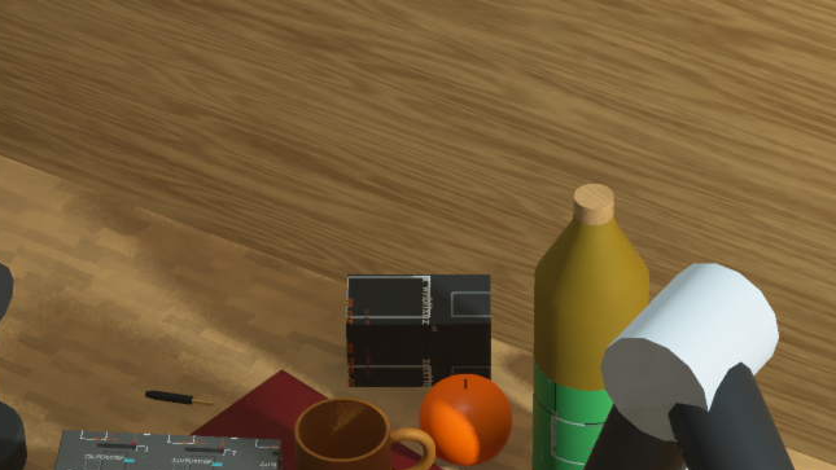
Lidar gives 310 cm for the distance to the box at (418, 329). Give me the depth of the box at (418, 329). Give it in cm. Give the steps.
Depth ≈ 310.0 cm (your figure)
No estimate is needed, so the answer is 310.0 cm.
